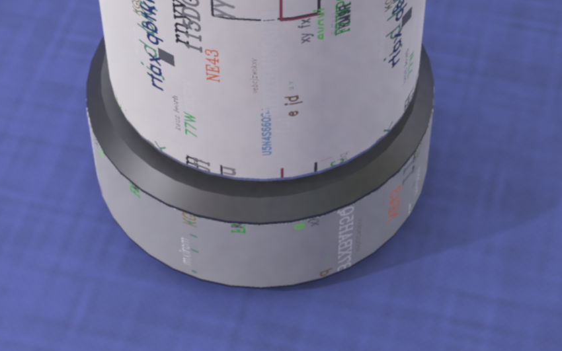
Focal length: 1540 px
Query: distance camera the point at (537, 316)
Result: 14.6 inches
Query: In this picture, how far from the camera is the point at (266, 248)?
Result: 14.1 inches
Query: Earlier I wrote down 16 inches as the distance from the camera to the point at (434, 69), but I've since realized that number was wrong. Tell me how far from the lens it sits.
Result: 16.5 inches
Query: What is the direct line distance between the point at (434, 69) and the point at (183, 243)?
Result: 3.8 inches
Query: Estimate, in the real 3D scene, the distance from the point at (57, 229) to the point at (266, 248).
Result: 2.4 inches
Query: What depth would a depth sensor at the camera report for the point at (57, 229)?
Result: 15.3 inches
